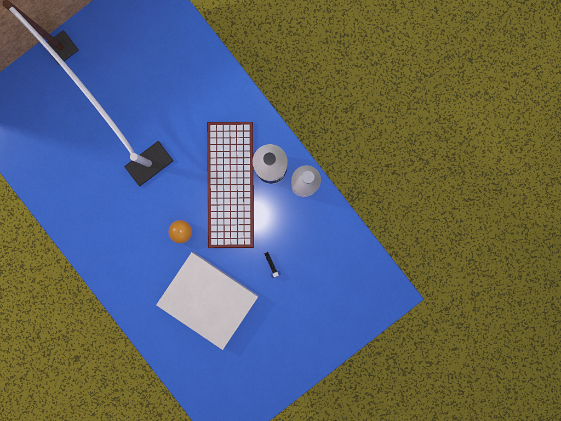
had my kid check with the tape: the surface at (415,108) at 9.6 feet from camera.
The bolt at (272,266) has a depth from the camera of 7.1 feet.
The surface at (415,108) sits 9.6 feet from the camera.
